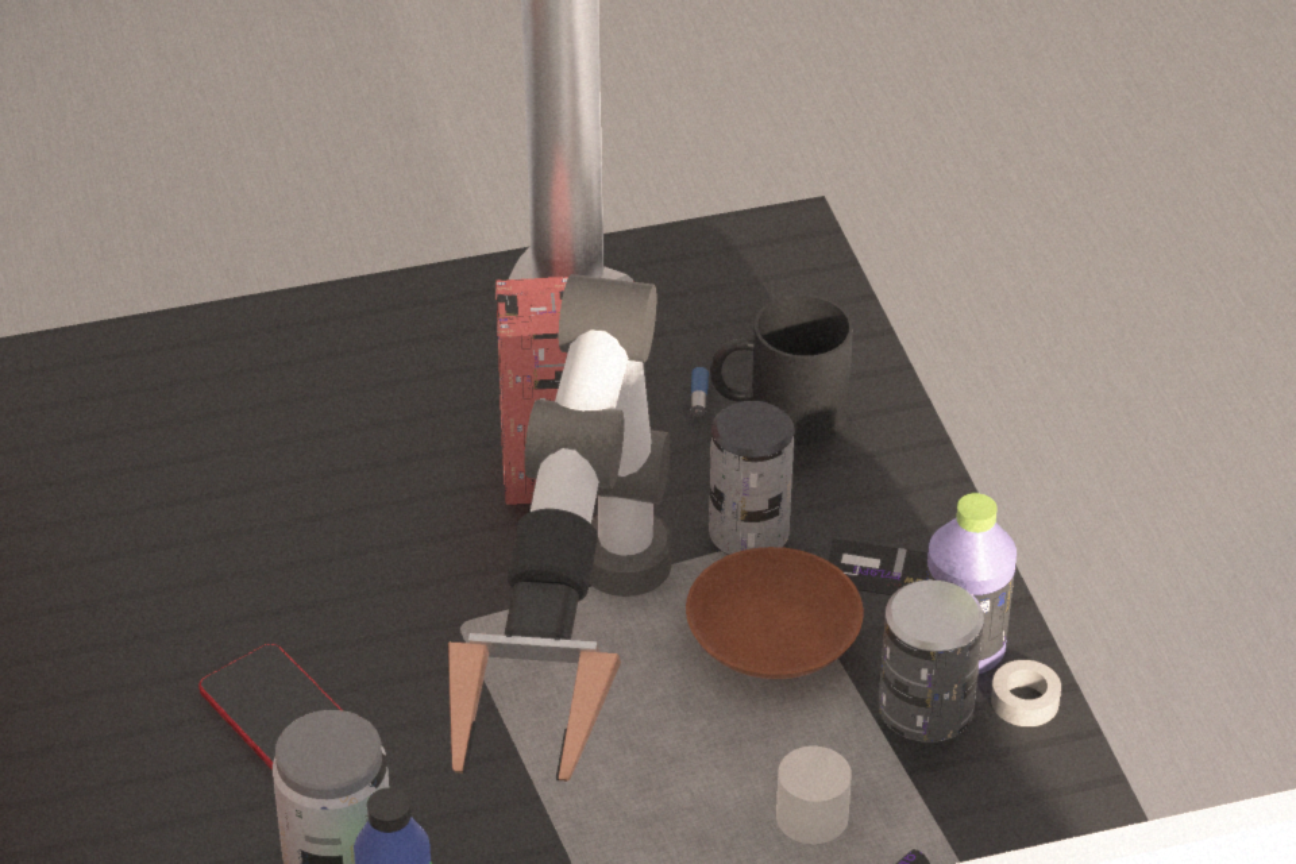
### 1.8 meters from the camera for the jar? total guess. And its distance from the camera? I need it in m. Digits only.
2.21

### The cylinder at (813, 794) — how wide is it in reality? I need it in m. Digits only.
0.05

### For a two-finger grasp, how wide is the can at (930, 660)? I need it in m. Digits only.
0.07

